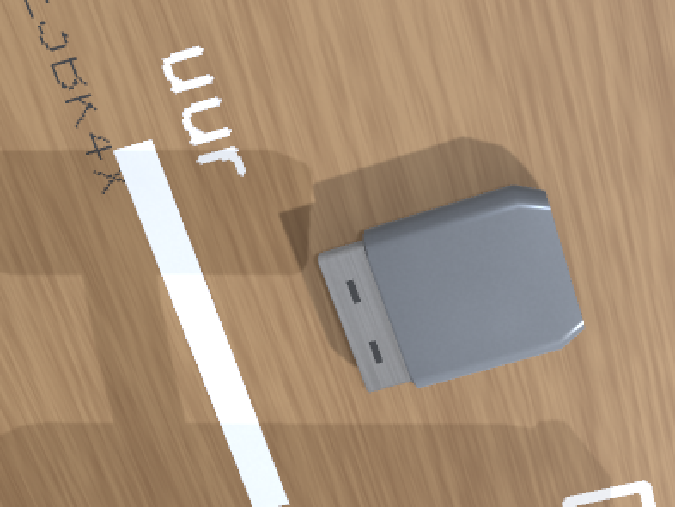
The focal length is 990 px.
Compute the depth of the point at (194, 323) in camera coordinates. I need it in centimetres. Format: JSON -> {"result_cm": 22.7}
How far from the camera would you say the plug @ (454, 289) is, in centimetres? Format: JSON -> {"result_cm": 20.6}
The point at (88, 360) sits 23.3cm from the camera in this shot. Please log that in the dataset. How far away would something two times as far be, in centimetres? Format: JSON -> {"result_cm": 46.6}
